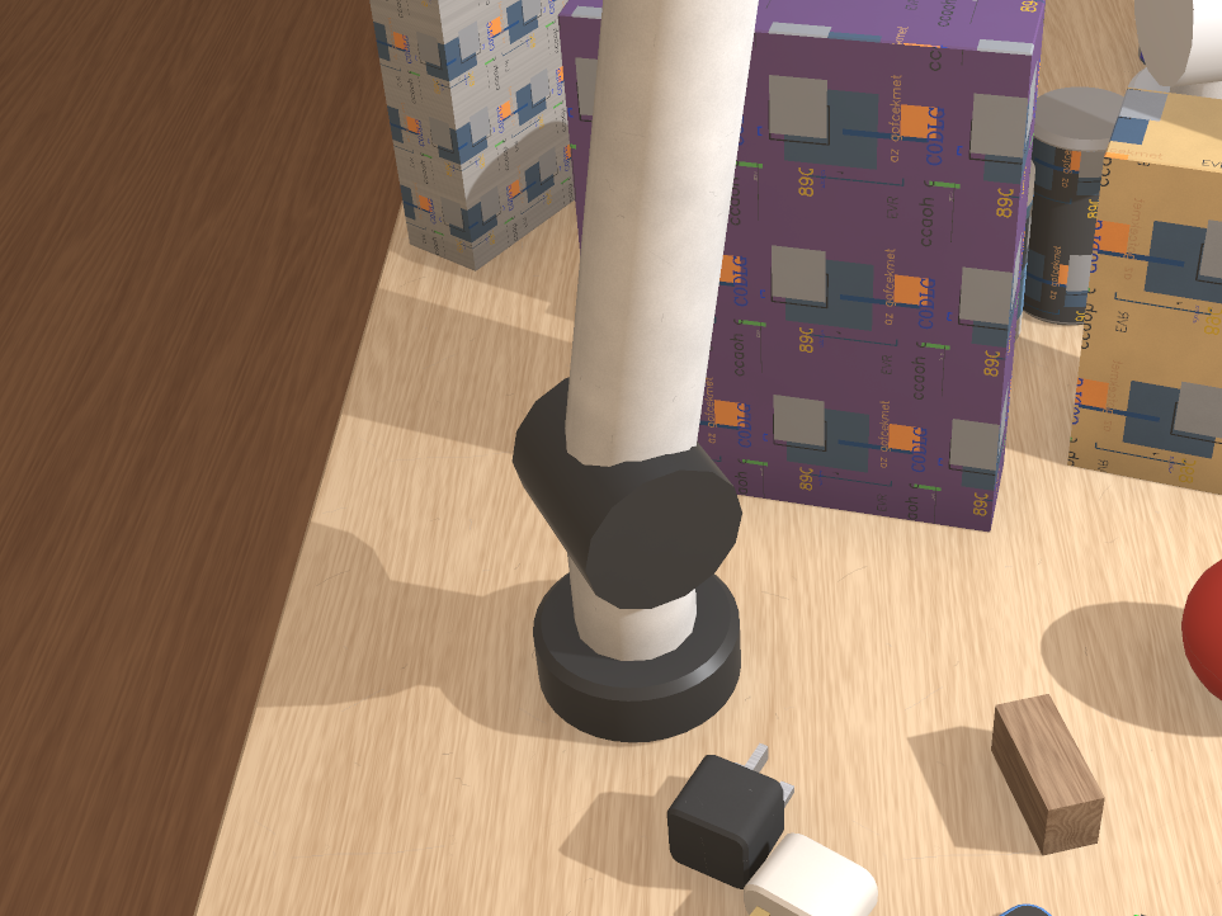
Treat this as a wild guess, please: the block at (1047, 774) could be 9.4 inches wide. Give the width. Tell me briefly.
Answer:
Approximately 1.3 inches.
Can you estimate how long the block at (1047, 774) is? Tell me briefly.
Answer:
2.5 inches.
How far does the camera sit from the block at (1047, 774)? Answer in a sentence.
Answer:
The block at (1047, 774) sits about 28.5 inches away.
